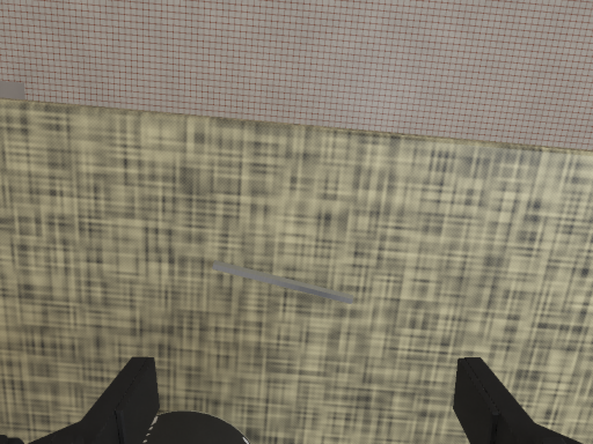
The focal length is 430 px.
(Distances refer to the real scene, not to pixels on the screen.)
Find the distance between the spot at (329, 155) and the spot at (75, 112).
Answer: approximately 126 millimeters
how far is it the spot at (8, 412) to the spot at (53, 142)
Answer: approximately 166 millimeters
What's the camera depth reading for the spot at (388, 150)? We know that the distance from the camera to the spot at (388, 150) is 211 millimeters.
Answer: 211 millimeters
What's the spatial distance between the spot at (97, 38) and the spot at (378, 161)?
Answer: approximately 982 millimeters
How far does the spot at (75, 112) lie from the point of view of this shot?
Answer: approximately 209 millimeters
